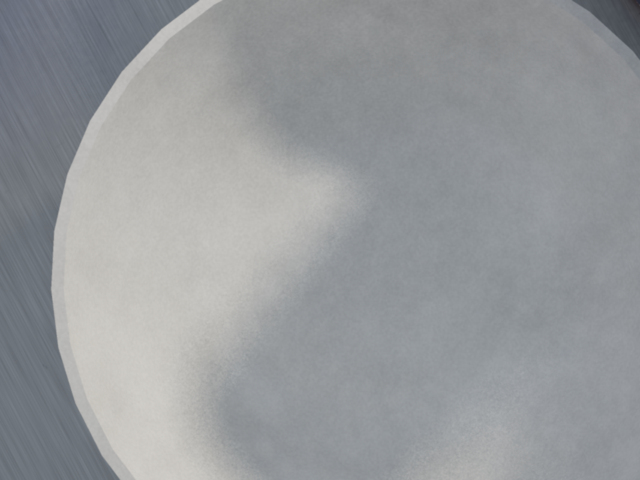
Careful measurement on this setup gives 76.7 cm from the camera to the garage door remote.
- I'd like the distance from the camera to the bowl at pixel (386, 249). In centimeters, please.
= 64
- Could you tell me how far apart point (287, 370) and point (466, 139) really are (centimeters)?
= 7.7
